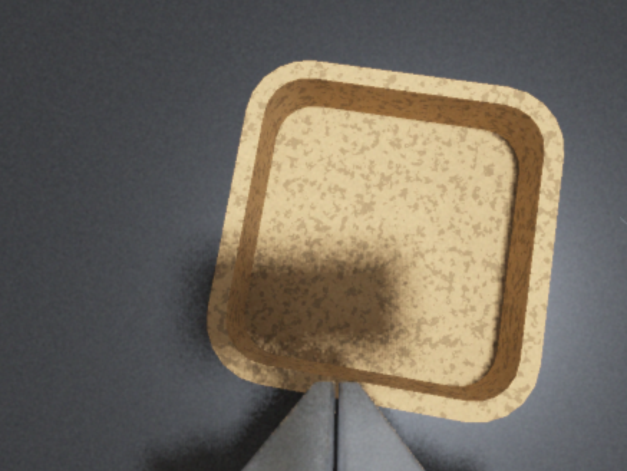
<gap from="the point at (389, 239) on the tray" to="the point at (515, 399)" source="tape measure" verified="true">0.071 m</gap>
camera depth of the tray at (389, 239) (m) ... 0.199
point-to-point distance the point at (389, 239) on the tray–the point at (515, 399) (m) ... 0.071
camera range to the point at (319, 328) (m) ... 0.198
